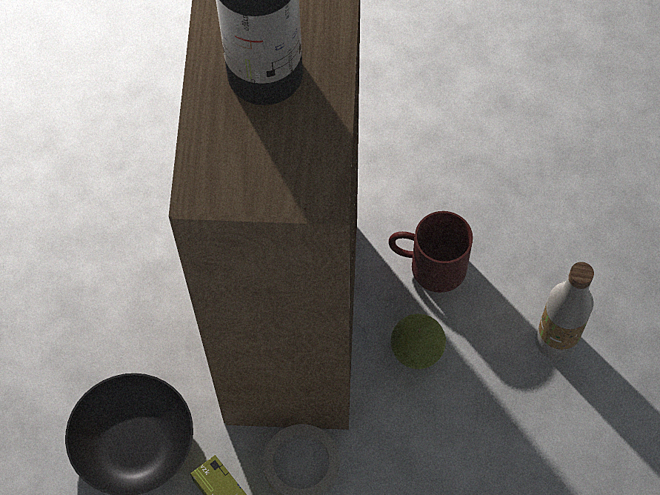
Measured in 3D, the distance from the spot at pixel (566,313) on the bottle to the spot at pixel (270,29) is 2.3 feet.
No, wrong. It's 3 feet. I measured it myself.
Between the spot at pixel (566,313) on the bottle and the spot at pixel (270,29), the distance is 3 feet.
